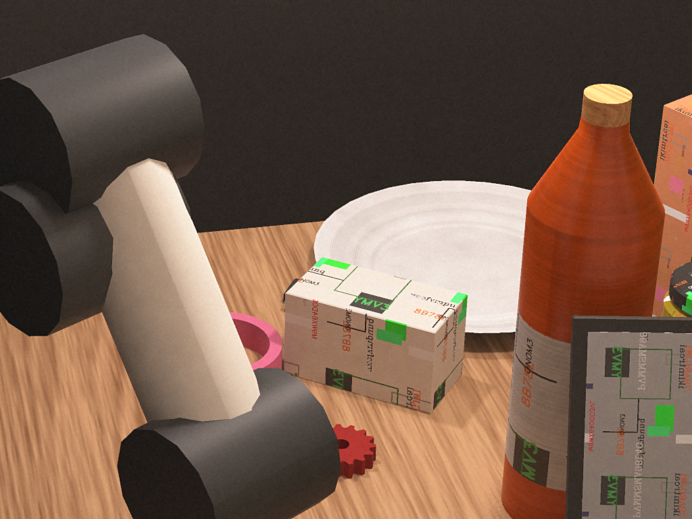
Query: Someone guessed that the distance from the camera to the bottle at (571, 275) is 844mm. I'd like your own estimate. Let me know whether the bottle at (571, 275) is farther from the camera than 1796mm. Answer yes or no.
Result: No
